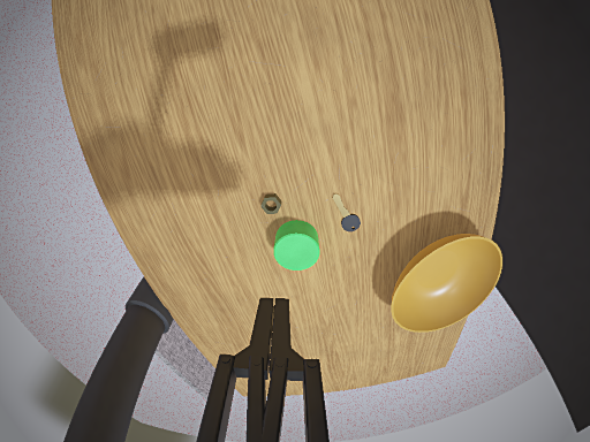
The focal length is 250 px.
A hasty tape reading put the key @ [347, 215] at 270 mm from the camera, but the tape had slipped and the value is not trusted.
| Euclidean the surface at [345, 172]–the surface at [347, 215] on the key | 51 mm |
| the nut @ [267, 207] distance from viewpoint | 272 mm |
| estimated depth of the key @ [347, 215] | 277 mm |
